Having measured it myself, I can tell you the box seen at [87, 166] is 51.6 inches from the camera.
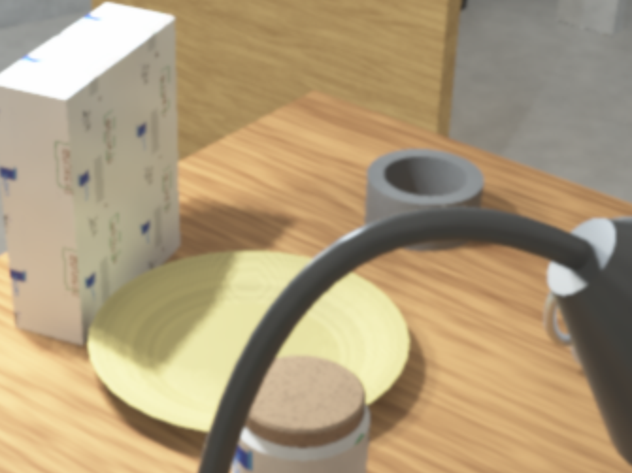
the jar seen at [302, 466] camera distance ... 41.8 inches.
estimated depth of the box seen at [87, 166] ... 51.6 inches.
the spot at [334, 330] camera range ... 55.3 inches.
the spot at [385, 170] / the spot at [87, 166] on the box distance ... 15.8 inches.
